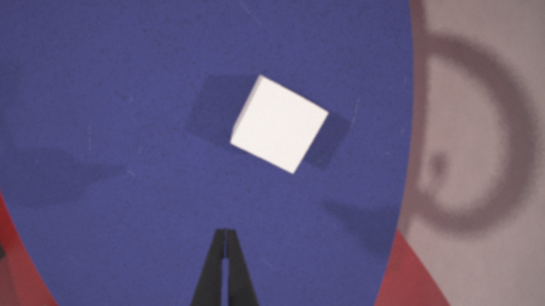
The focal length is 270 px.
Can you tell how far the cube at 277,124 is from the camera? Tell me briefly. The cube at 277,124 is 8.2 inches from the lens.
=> The depth is 8.2 inches.
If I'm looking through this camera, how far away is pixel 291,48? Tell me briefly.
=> 9.6 inches from the camera.
